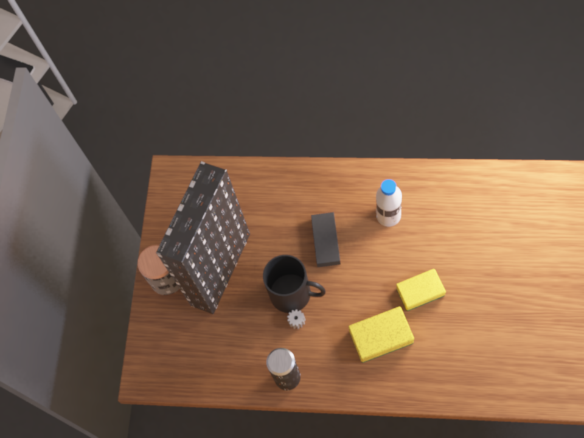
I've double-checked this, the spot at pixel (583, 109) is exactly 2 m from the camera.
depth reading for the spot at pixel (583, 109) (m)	2
